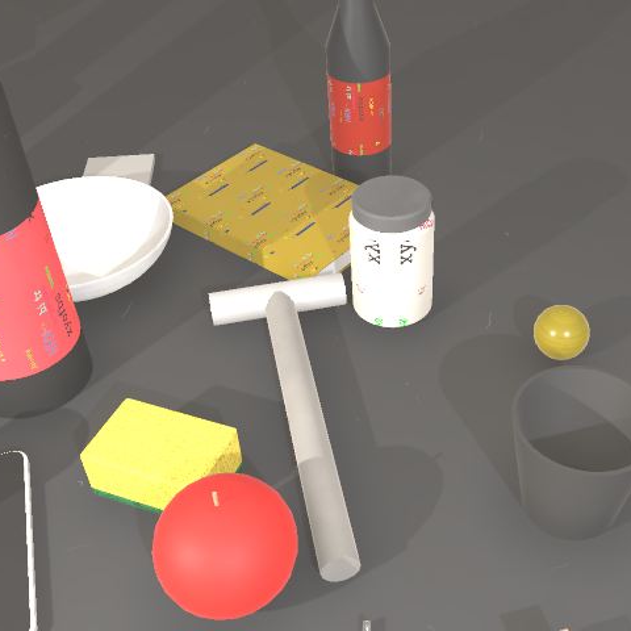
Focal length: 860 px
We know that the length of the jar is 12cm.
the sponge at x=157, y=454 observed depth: 55.5cm
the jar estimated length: 12cm
